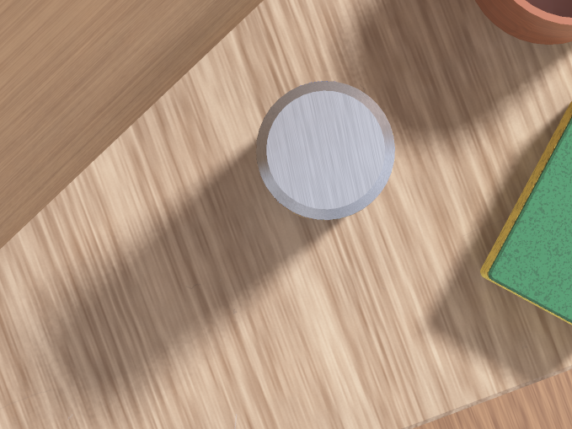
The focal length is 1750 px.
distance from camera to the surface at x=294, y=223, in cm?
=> Roughly 79.8 centimeters.
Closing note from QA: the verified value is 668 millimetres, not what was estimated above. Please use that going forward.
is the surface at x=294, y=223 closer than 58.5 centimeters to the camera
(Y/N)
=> N
